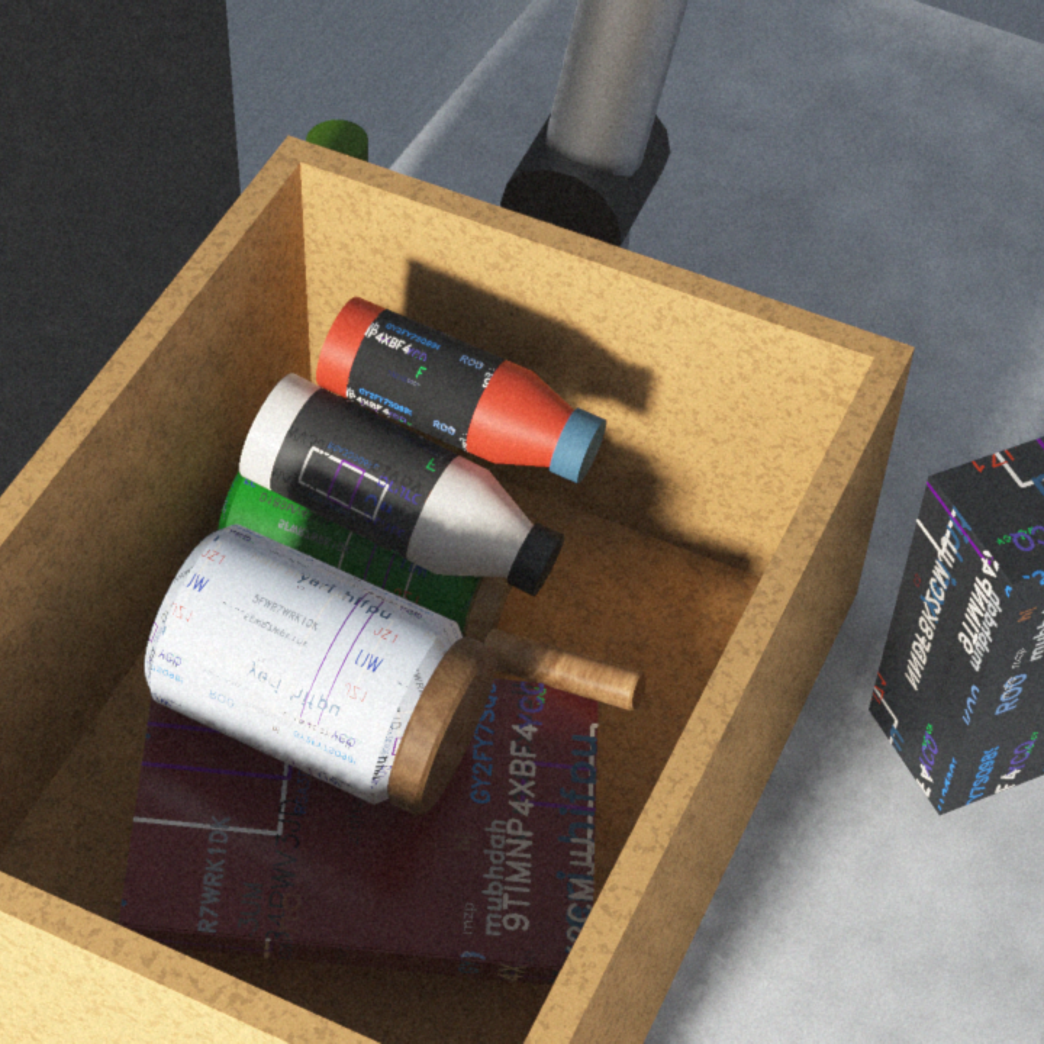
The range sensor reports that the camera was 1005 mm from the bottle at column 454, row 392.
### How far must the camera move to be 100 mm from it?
905 mm.

